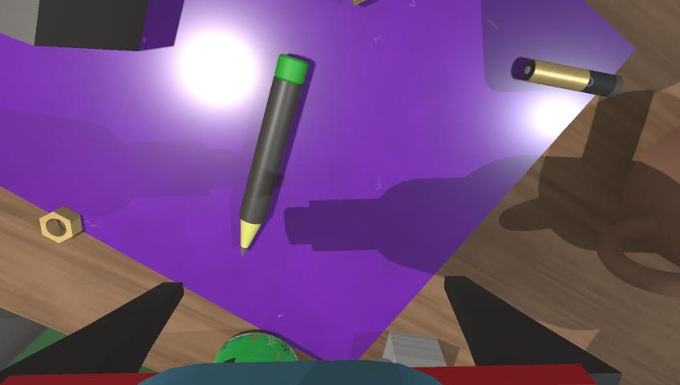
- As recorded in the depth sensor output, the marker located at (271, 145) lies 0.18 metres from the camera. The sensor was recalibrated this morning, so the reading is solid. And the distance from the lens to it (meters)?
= 0.18
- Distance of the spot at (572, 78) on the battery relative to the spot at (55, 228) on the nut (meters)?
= 0.274
